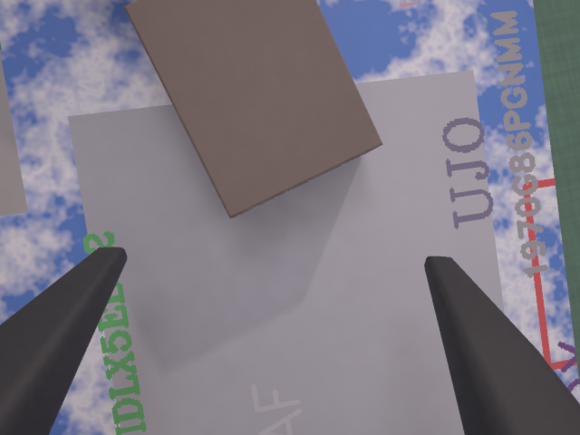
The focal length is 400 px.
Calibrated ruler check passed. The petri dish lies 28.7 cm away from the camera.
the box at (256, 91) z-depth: 13.7 cm
